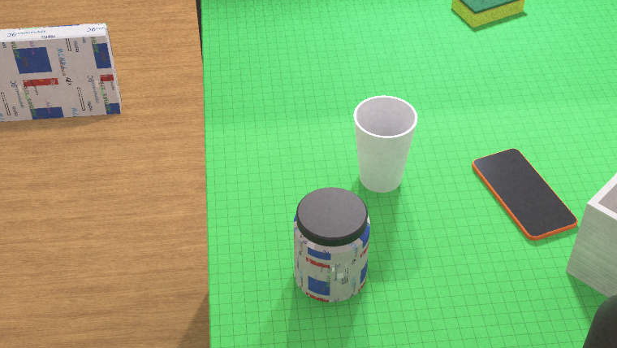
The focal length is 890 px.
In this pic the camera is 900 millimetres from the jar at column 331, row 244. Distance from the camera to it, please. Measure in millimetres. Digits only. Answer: 900
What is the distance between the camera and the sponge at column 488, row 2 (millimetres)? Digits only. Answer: 1319
